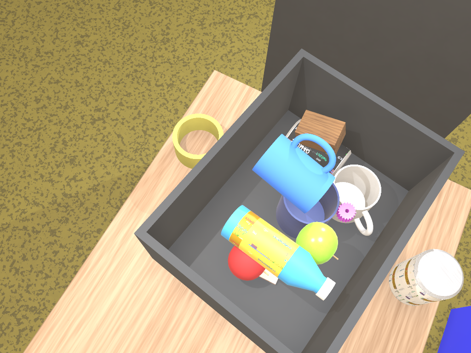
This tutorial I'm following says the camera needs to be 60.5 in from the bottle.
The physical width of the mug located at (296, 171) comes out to 4.1 in.
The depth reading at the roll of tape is 31.8 in.
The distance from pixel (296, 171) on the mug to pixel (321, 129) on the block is 4.7 in.
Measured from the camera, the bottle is 23 in away.
